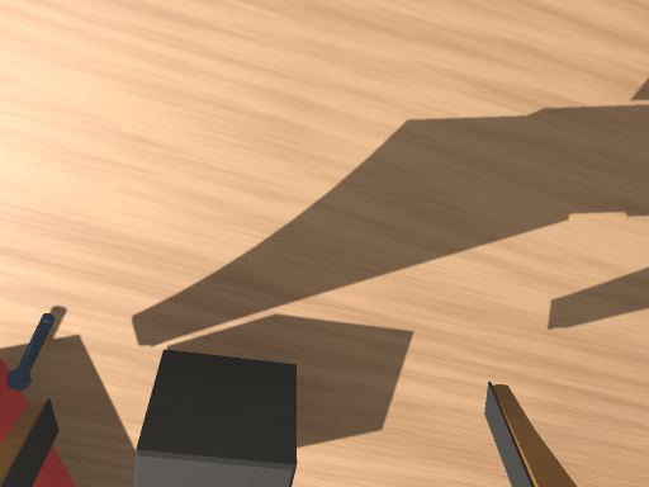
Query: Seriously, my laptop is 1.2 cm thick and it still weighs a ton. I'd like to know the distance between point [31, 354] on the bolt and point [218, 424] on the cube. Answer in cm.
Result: 4.9
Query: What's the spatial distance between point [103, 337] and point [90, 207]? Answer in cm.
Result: 3.5
